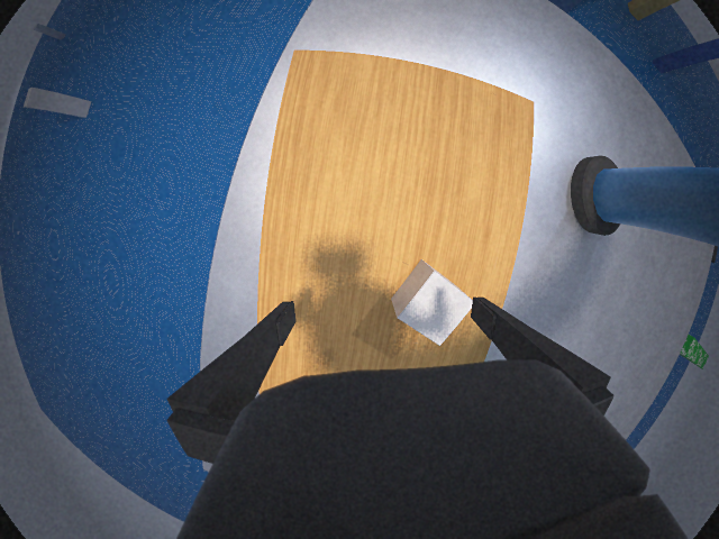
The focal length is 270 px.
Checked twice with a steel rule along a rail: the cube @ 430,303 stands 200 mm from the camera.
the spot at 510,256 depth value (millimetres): 238
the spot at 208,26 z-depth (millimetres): 802
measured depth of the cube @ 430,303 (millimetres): 200
